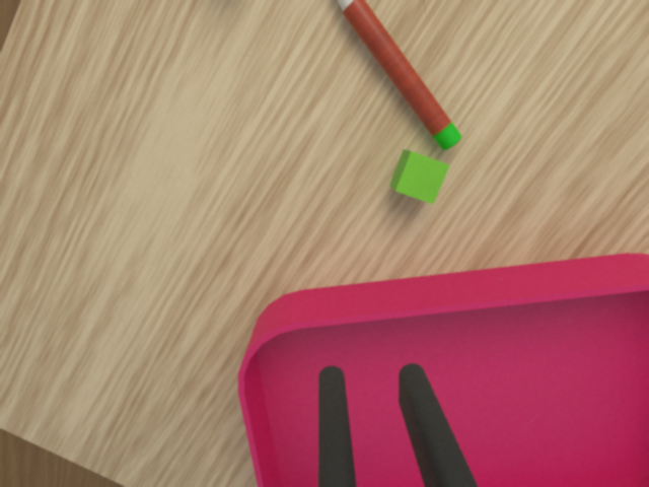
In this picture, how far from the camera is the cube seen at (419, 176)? 8.2 in
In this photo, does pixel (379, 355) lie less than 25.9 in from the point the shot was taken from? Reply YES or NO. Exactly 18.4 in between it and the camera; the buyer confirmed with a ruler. YES
